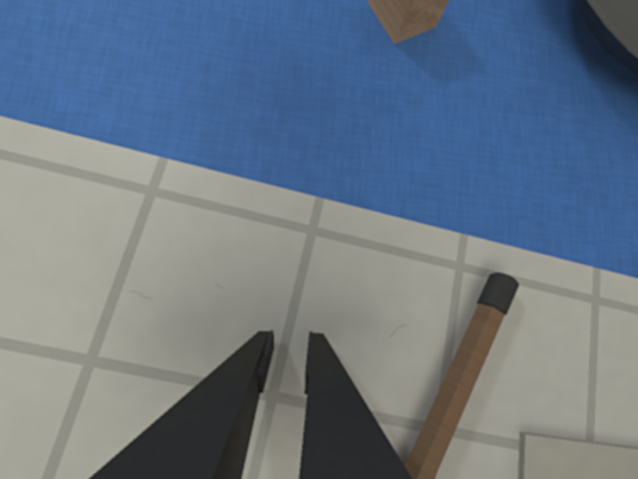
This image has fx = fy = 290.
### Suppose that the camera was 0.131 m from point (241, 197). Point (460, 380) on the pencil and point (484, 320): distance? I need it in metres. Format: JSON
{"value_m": 0.026}

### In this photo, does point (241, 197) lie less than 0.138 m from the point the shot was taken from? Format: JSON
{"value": true}

